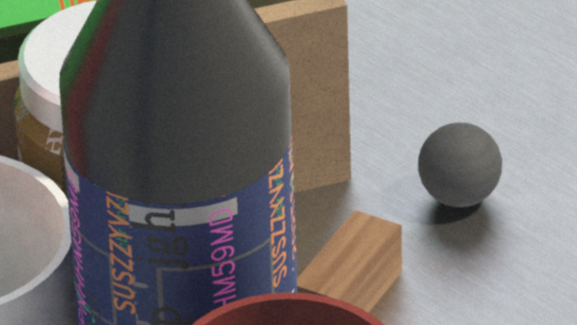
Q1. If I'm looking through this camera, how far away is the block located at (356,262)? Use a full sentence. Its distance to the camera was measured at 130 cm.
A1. Along the camera's viewing axis, the block located at (356,262) is 130 cm out.

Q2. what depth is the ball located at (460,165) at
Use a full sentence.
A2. The z-distance from the camera to the ball located at (460,165) is 133.4 cm.

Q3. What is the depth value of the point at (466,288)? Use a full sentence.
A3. The camera is separated from the point at (466,288) by 131.9 cm.

